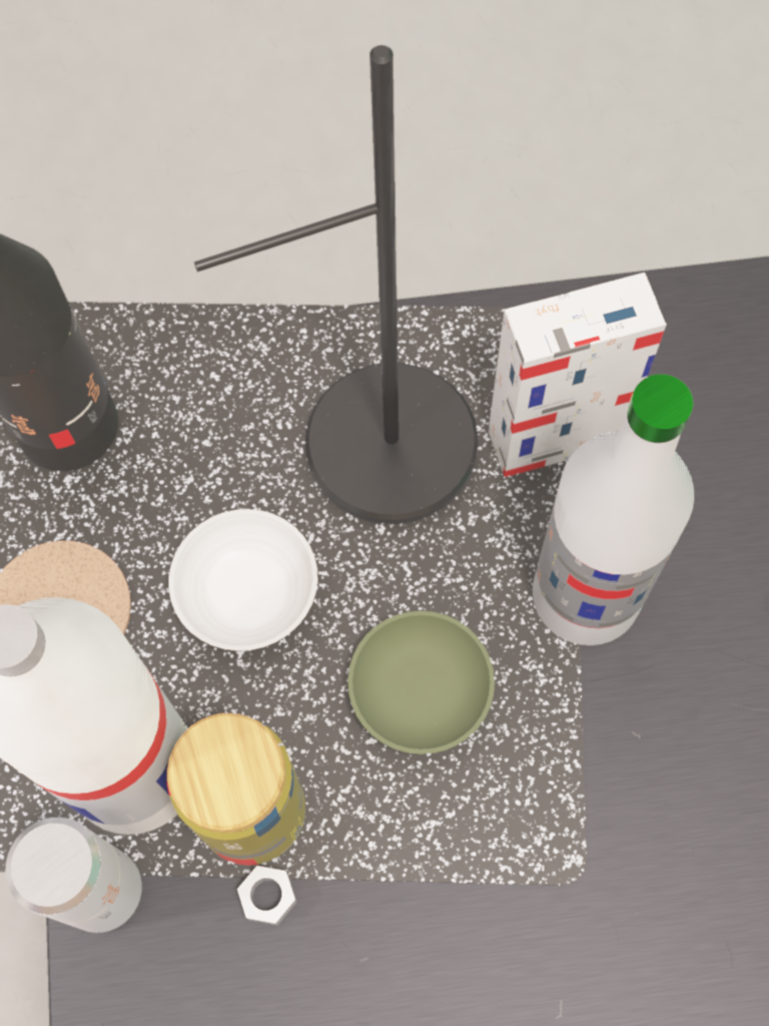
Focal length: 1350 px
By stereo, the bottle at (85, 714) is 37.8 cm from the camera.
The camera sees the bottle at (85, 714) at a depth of 37.8 cm.
